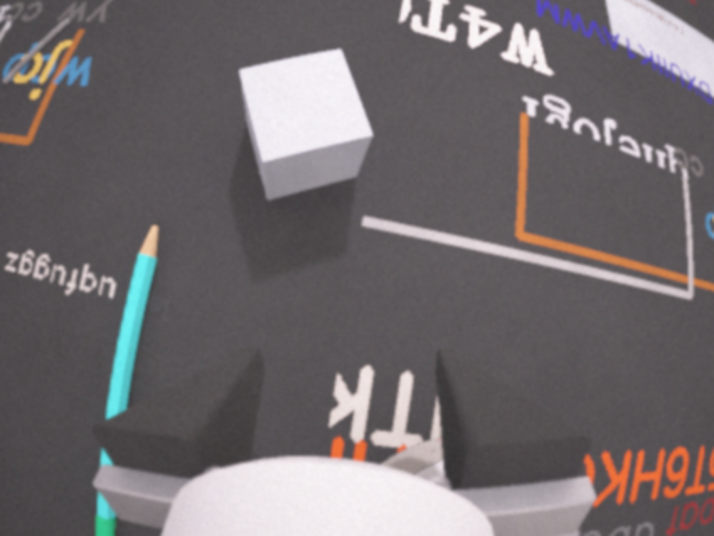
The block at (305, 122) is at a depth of 0.133 m.
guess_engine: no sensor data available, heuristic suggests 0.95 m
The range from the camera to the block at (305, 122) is 0.133 m.
